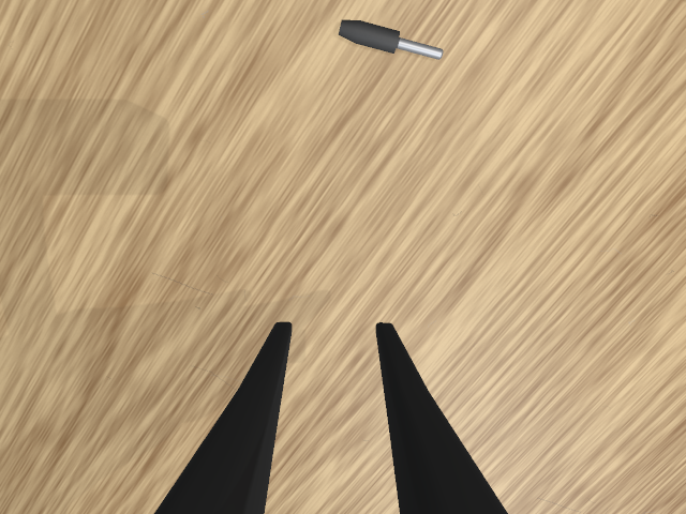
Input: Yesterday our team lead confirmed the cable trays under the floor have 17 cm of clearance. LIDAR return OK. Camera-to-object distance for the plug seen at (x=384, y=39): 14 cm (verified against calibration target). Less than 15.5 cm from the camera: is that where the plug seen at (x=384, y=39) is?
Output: yes
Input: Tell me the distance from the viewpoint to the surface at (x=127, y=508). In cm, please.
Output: 19.7 cm.
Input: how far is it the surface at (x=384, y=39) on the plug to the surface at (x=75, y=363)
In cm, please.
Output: It comes to 14.7 cm.
